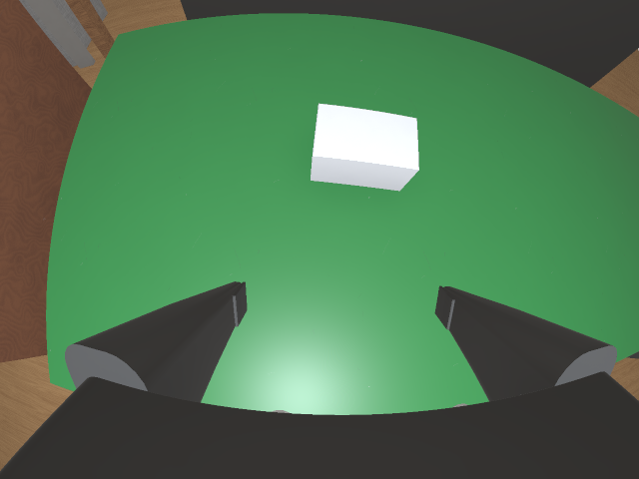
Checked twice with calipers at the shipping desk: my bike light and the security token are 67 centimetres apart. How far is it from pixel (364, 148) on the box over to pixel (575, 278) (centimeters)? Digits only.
32.6
